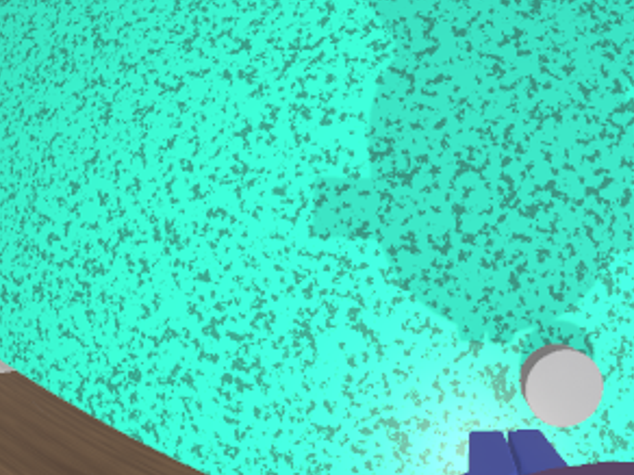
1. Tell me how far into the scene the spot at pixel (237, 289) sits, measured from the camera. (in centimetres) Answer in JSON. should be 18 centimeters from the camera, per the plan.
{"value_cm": 23.9}
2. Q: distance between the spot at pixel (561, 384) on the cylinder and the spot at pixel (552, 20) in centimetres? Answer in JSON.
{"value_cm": 15.4}
